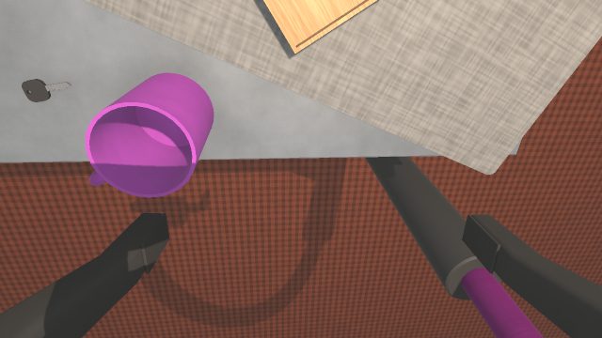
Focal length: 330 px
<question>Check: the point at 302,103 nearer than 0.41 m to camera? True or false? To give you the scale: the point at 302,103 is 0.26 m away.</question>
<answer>true</answer>
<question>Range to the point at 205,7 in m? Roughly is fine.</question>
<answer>roughly 0.22 m</answer>
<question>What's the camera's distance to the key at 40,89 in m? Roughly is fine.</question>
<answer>roughly 0.23 m</answer>
